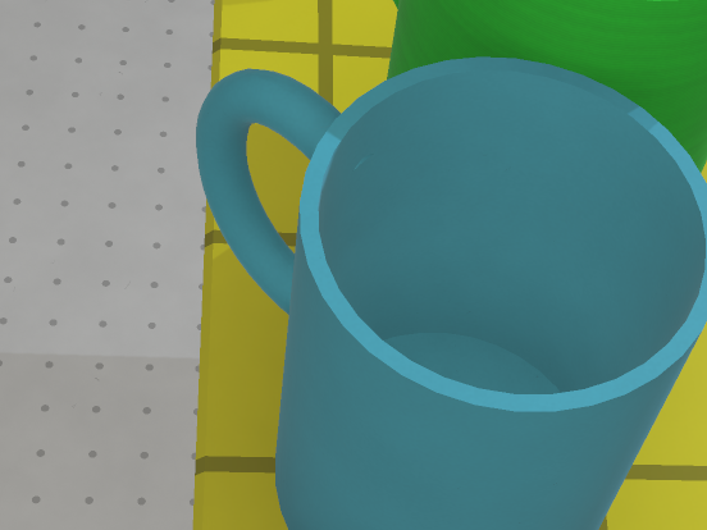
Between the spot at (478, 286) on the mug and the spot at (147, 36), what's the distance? 109.1 cm
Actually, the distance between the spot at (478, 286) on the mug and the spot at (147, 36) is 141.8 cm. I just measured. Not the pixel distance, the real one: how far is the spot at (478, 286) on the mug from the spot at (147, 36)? 141.8 cm
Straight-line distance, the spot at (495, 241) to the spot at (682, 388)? 8.4 cm
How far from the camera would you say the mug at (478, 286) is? 43.7 cm
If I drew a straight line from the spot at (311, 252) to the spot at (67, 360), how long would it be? 127.5 cm
